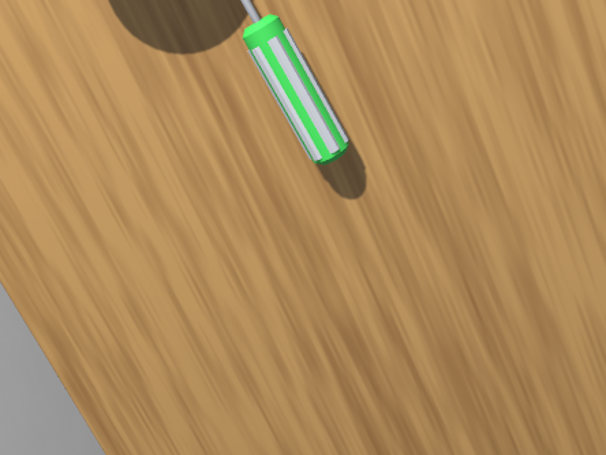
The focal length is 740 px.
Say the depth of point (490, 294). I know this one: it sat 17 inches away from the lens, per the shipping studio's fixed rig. That's 17 inches.
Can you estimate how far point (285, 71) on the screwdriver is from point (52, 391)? I get 32.2 inches.
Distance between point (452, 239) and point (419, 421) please I get 4.8 inches.
